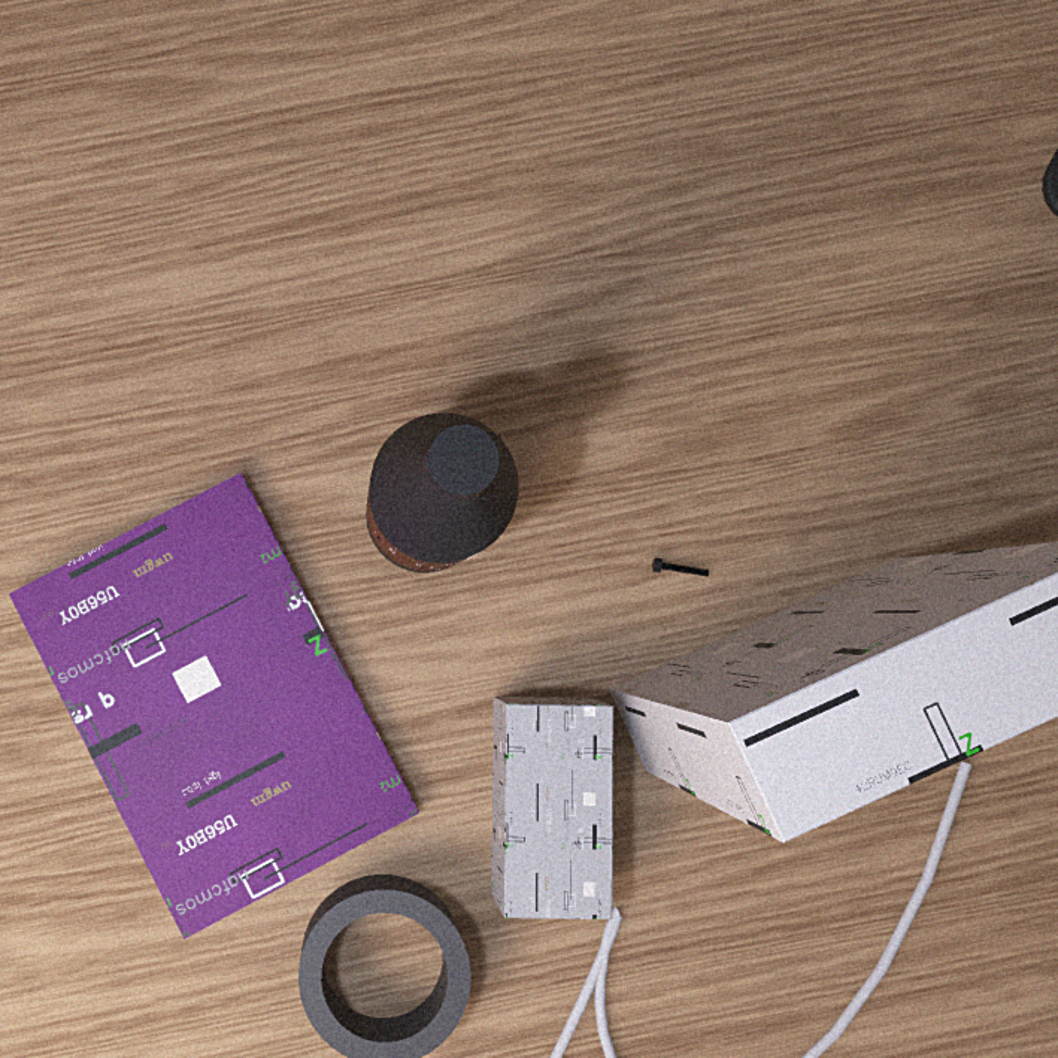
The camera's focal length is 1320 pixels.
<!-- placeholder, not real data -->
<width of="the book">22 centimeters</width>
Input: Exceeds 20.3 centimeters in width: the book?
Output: Nope.
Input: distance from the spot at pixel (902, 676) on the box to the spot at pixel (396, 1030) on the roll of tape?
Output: About 39.5 centimeters.
